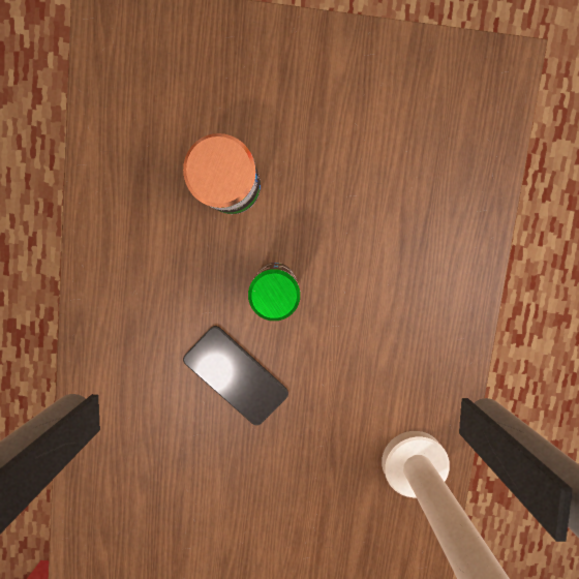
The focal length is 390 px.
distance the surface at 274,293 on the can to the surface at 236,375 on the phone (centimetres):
18.8
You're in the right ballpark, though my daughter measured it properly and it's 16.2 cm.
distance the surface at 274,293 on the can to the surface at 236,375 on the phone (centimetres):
16.2
